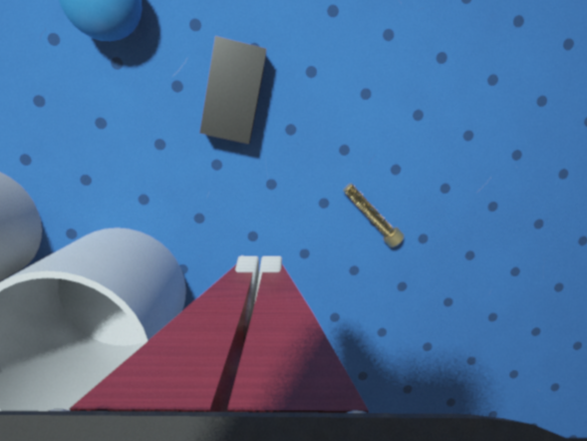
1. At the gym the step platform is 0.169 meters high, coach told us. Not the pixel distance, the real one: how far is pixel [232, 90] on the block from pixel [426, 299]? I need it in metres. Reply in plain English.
Around 0.189 meters, point to point.
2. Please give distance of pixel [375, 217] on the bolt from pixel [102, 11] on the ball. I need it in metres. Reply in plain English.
It comes to 0.187 meters.
